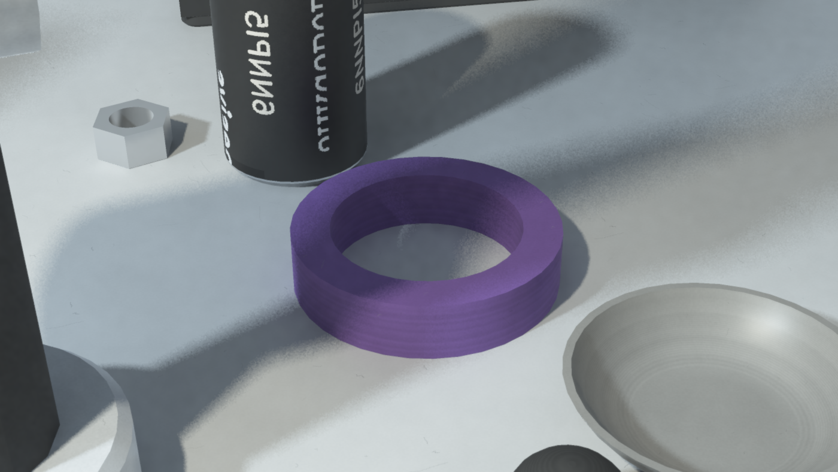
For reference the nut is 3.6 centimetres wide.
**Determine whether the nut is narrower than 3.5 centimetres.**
No.

